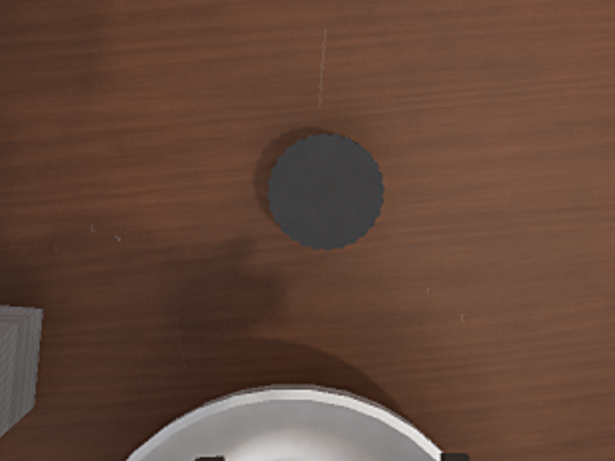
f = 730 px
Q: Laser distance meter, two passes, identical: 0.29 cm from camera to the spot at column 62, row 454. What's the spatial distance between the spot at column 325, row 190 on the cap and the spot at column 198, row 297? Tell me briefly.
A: It comes to 0.067 meters.
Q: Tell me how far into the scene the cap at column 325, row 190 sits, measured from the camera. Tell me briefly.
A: The cap at column 325, row 190 sits about 0.253 meters away.
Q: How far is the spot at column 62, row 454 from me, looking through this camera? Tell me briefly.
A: That 0.29 cm doesn't fit this picture. I'd estimate 0.294 meters.
